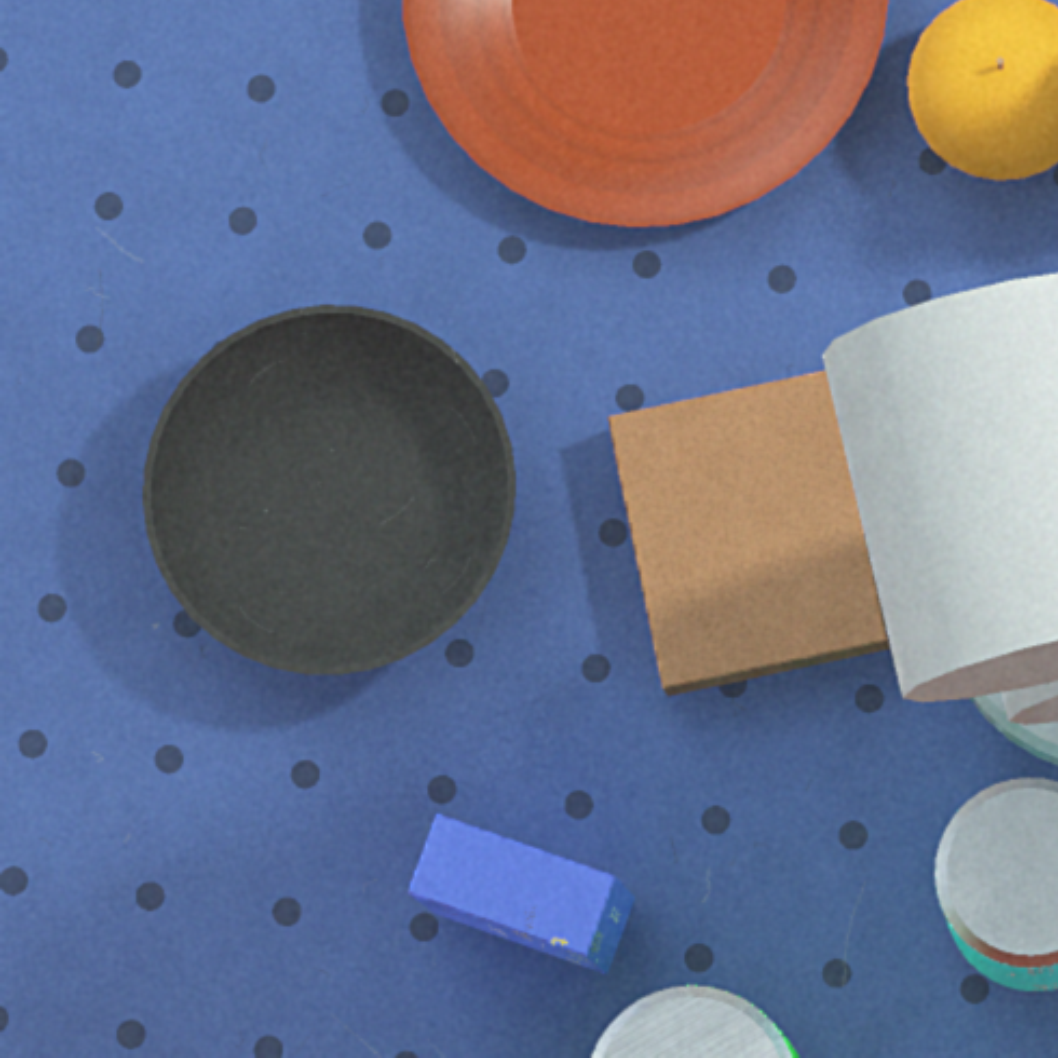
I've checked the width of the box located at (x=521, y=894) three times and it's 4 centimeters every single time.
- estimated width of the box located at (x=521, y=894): 4 centimeters
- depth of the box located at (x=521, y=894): 275 centimeters
